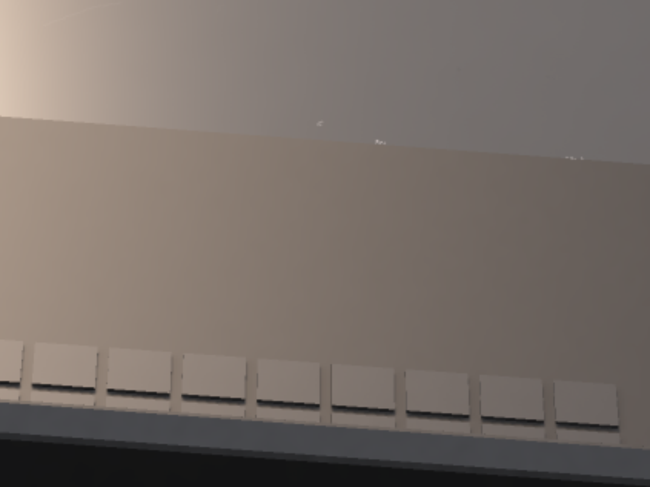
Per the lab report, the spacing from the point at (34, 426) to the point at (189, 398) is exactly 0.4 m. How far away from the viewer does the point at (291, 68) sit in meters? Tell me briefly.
1.756 m.
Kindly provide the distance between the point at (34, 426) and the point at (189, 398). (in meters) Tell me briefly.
Using the given value, 0.4 m.
